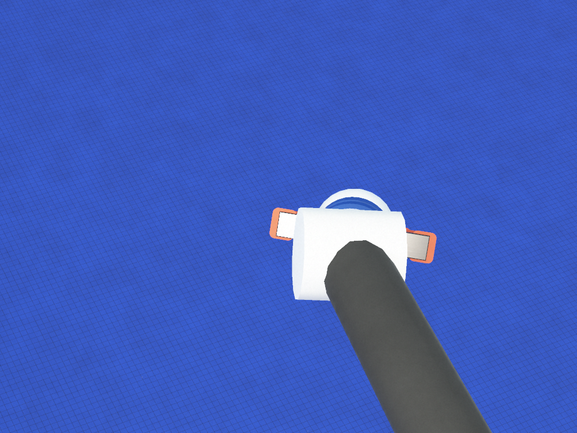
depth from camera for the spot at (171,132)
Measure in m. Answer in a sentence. Seen from the camera, the spot at (171,132) lies at a depth of 2.611 m.
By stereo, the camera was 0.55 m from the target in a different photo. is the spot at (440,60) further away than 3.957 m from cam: No
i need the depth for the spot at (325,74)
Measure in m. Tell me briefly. The depth at the spot at (325,74) is 2.769 m.
